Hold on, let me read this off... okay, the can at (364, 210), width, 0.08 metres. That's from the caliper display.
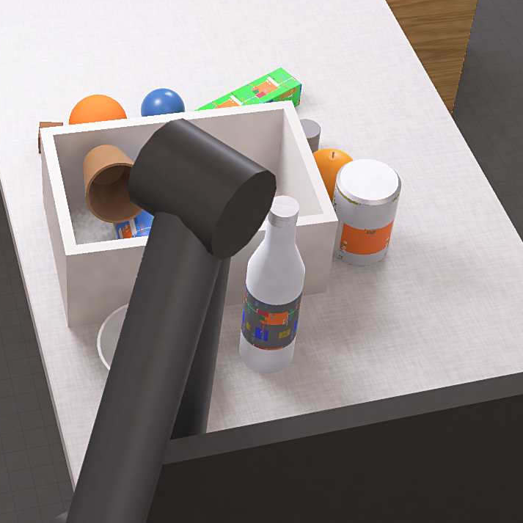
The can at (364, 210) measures 0.08 metres across.
